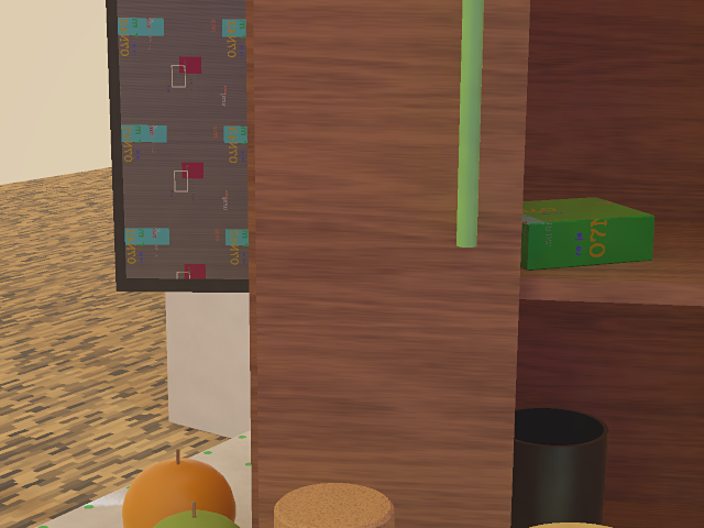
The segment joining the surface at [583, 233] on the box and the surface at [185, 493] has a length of 31 centimeters.
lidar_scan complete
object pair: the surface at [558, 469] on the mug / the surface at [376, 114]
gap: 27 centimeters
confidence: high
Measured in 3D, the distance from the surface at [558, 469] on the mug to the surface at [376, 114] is 27 centimeters.
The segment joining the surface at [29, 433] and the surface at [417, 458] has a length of 238 centimeters.
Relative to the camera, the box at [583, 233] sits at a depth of 74 centimeters.
